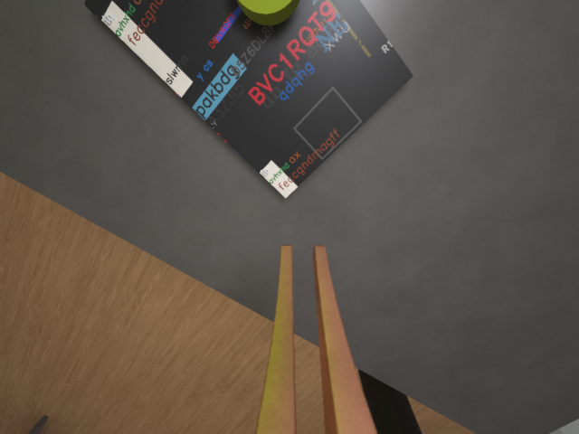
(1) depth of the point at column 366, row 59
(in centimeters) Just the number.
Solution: 17.5
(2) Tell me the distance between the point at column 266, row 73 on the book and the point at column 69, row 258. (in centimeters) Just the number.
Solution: 139.3
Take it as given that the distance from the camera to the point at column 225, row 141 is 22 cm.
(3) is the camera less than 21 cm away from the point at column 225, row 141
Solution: No
